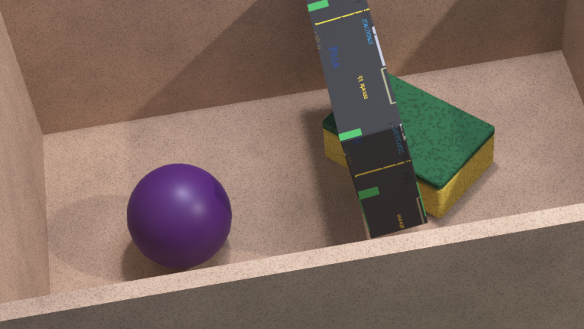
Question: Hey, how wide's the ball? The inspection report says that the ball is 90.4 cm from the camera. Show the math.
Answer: Depth = 90.4 cm, as given
Edges: (142, 178), (216, 252)
Size in pixels = √((216 − 142)² + (252 − 178)²) = 105 px
Focal length ≈ 1330 px
True size = depth × size in pixels / focal length = 90.4 × 105 / 1330 = 7.1 cm
